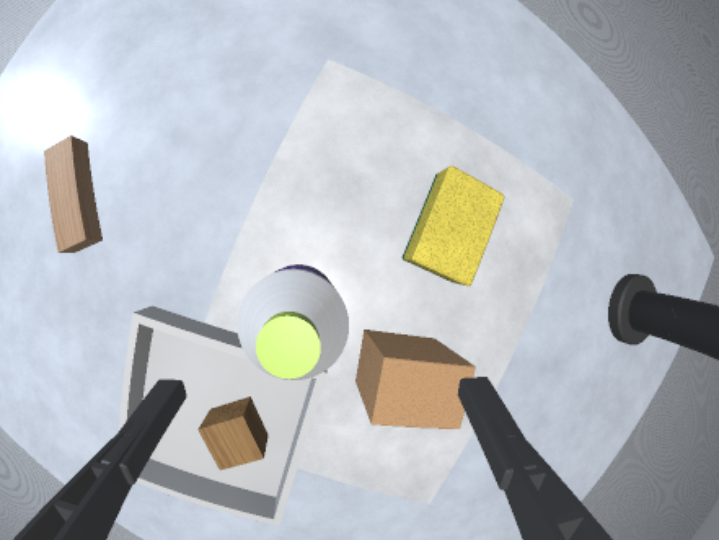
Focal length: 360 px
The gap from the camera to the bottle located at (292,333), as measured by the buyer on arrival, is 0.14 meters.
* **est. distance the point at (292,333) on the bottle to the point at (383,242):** 0.161 meters
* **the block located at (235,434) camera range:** 0.236 meters
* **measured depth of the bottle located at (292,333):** 0.14 meters
